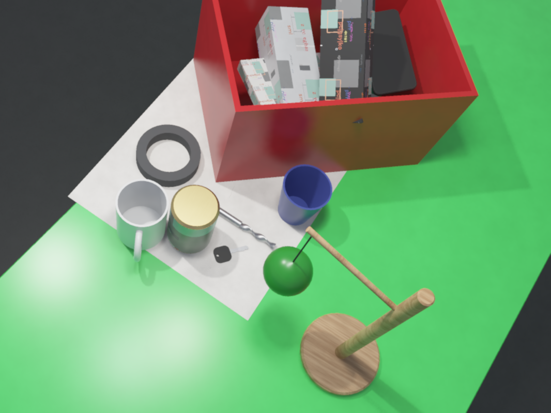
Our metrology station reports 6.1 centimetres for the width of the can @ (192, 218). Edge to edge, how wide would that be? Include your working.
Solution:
Real size ~ 6.1 cm (your figure)
No estimate is needed, so the answer is 6.1 cm.
